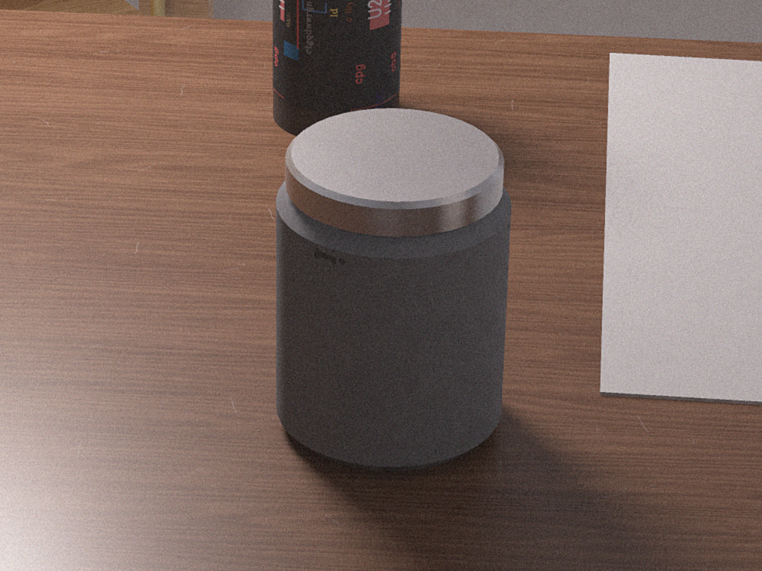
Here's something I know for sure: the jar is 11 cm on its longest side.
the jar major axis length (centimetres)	11
